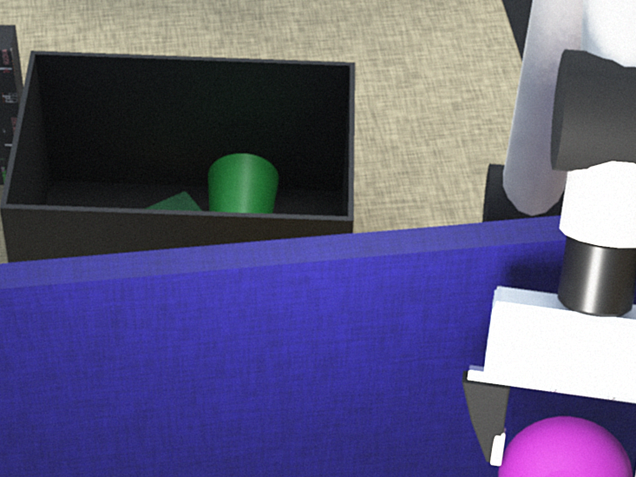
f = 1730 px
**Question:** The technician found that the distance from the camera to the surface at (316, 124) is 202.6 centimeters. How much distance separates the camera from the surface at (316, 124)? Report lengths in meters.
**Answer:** 2.026 m

